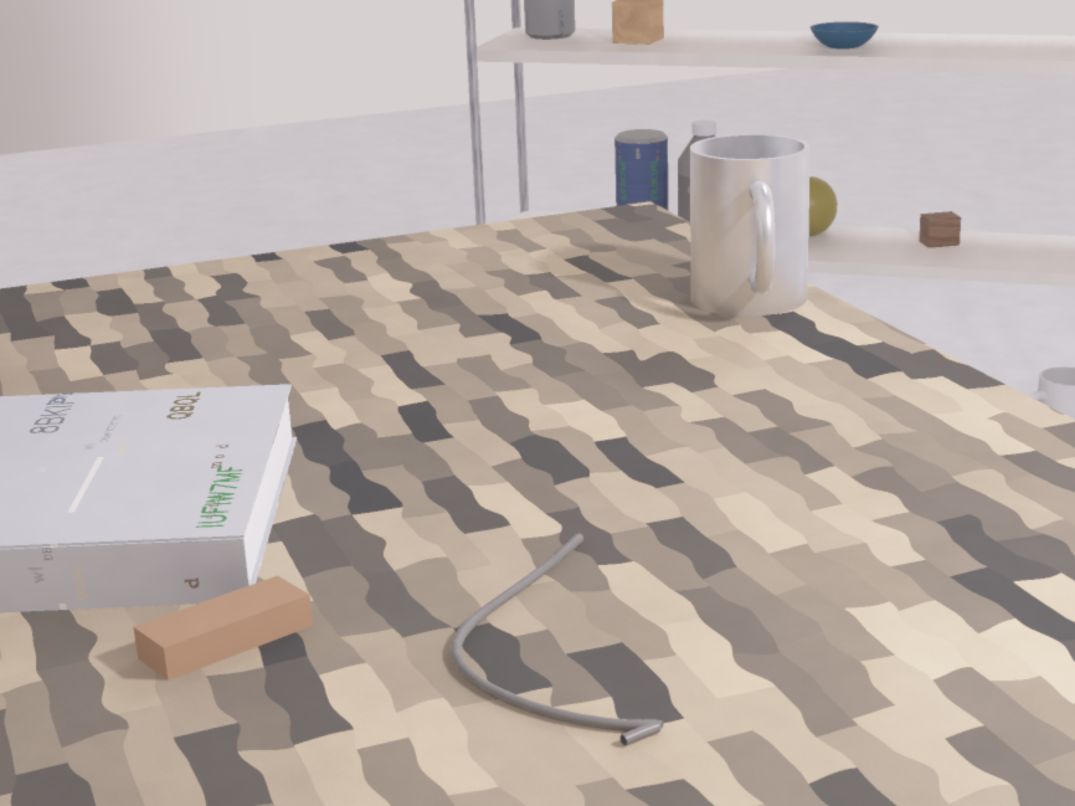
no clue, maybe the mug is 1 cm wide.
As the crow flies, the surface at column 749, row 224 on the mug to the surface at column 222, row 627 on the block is 44.3 cm.
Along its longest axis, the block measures 6.5 cm.
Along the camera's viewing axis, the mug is 97.3 cm out.
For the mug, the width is 6.3 cm.
